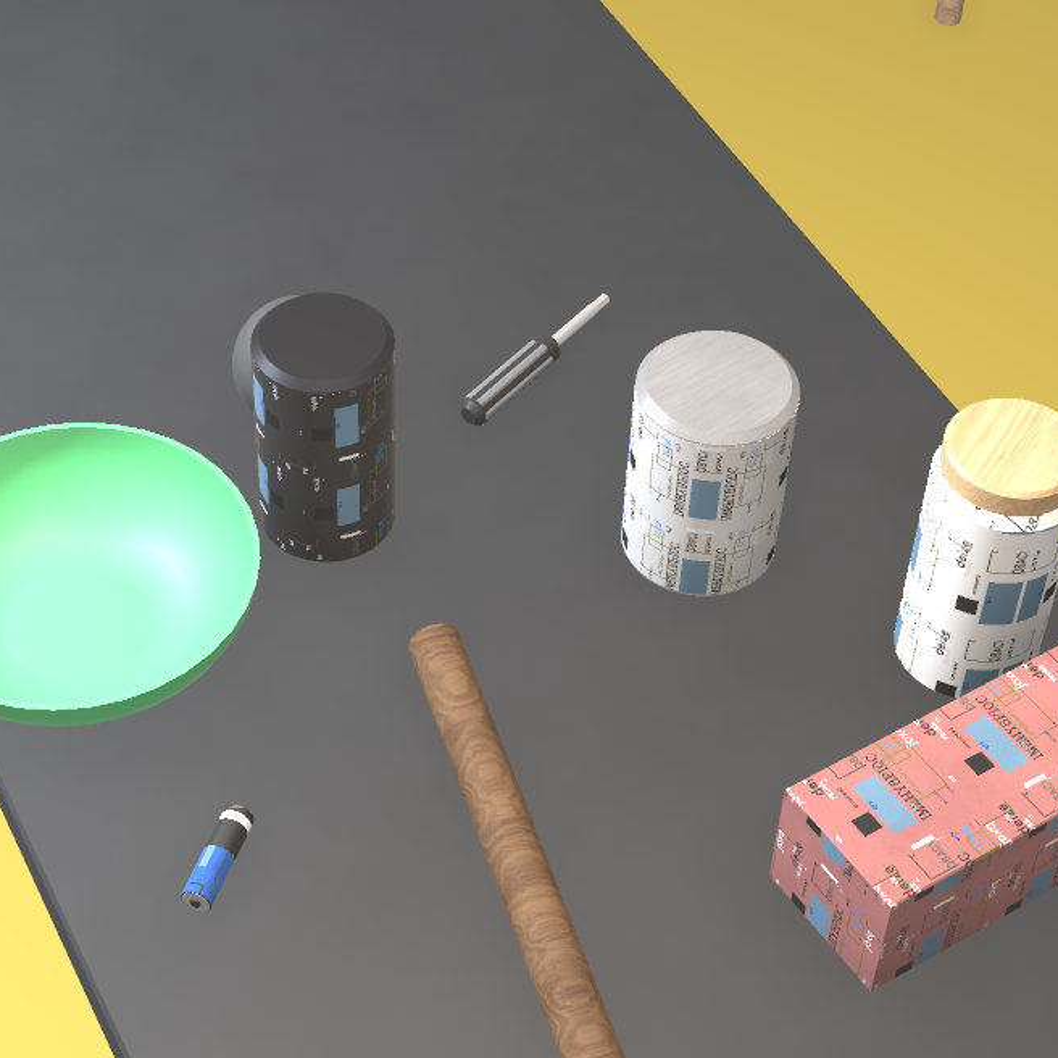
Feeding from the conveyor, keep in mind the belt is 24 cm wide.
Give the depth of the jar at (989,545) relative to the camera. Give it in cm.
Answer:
That's 111 cm.
